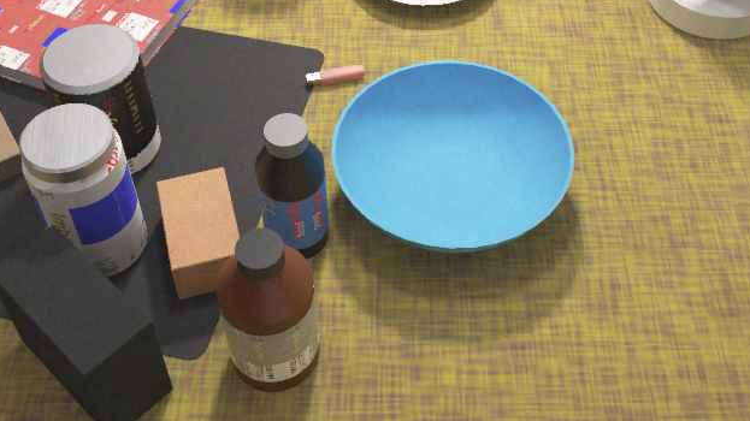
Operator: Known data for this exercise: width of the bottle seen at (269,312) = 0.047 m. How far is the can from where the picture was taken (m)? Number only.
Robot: 0.592
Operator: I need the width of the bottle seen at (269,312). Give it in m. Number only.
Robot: 0.047
